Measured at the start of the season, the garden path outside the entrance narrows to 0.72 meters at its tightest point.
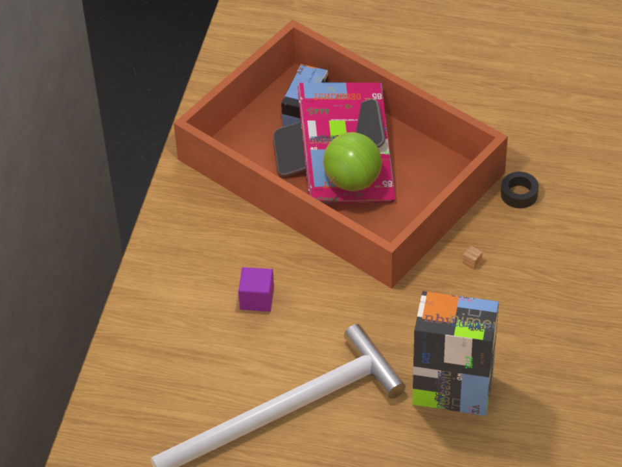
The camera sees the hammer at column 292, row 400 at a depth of 2.39 meters.
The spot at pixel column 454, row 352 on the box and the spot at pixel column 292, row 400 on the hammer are 0.22 meters apart.
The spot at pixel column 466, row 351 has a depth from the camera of 2.3 meters.
